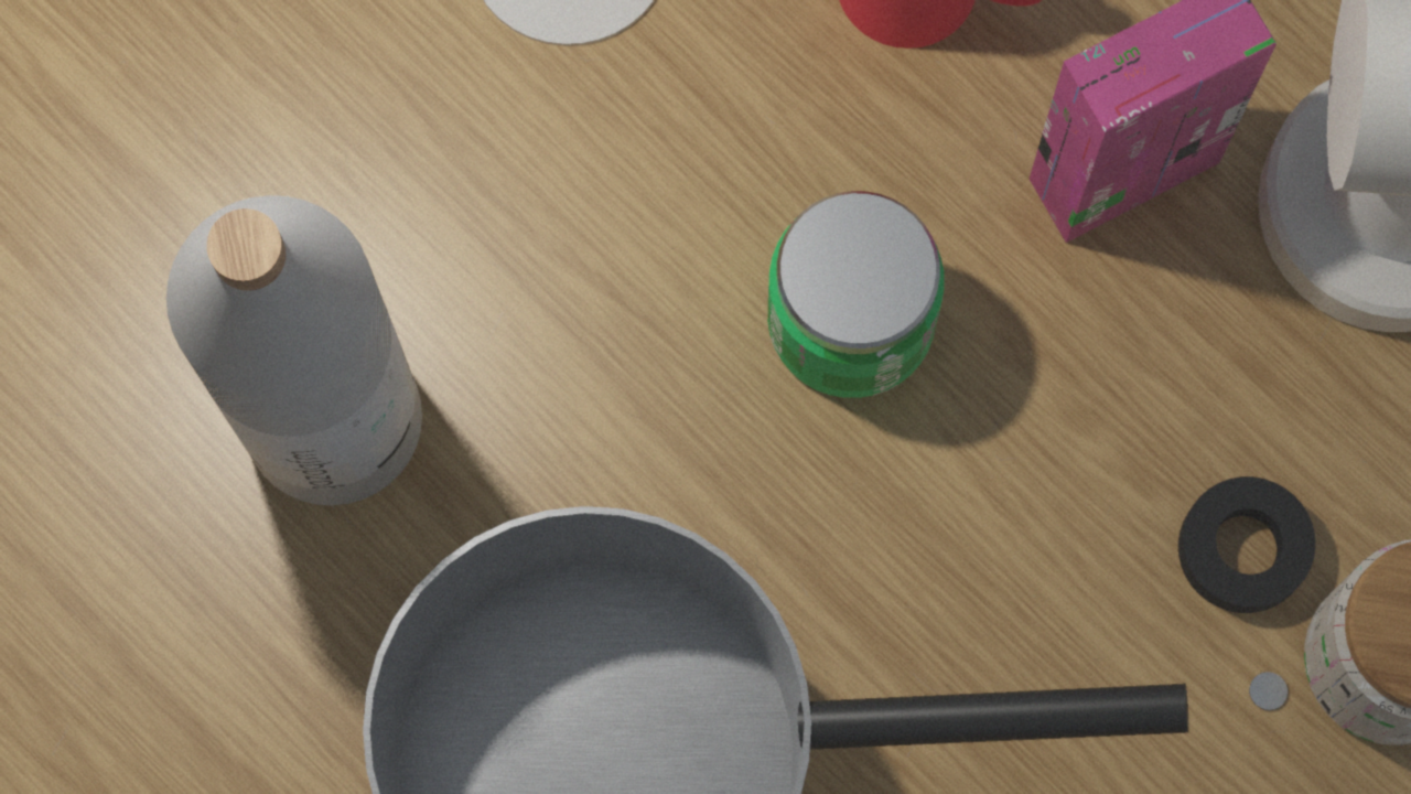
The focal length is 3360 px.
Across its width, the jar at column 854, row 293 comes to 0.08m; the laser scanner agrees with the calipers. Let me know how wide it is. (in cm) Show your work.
Actual size = 8.0 cm (given)
Answer: 8.0 cm
